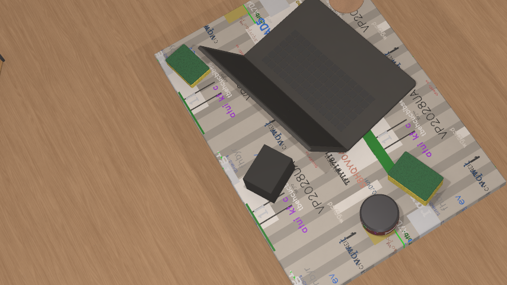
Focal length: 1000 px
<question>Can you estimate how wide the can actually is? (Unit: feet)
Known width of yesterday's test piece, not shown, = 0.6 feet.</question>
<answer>0.3</answer>
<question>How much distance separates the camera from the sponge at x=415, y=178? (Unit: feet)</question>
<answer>7.1</answer>
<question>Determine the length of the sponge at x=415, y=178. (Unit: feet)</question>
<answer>0.4</answer>
